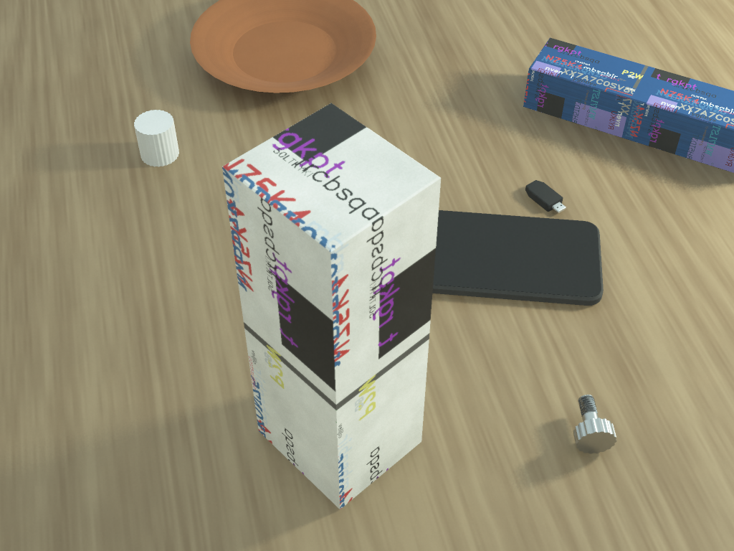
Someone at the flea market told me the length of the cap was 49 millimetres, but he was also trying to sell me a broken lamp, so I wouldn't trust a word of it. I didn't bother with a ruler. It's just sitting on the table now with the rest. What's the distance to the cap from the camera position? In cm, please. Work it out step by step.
Actual size ~ 4.3 cm
Edges: (151, 110), (162, 166)
Size in the image = sqrt((162 - 151)**2 + (166 - 110)**2) = 57 px
Focal length ~ 1030 px
Depth = focal length * actual size / size in the image = 1030 * 4.3 / 57 = 77.7 cm
